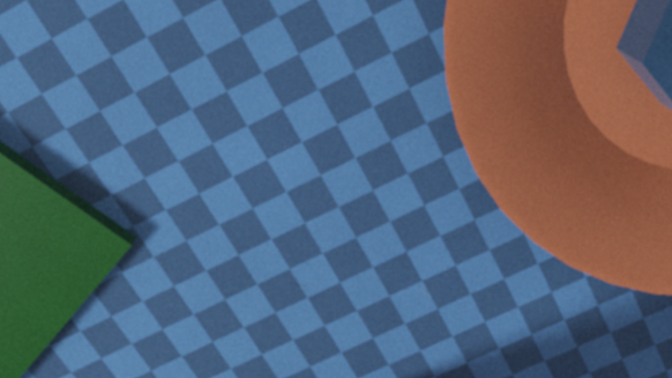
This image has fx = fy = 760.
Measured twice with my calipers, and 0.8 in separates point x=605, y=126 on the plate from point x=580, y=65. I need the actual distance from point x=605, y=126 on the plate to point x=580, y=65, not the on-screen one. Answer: 0.8 in
